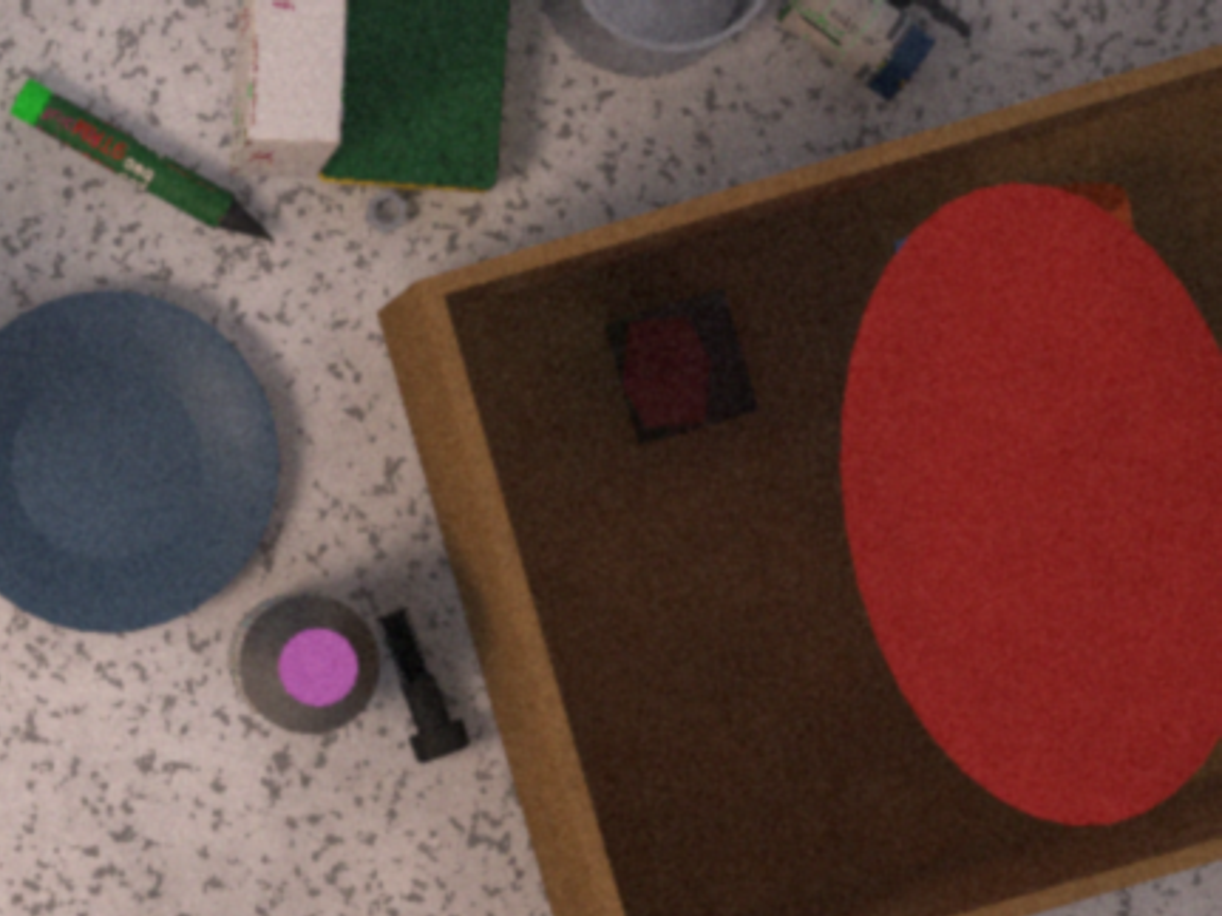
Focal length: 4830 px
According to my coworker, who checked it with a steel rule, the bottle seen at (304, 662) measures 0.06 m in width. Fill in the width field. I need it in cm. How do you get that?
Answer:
Physical span: about 6.0 cm (from the question)
There's nothing to calculate: the width is 6.0 cm.
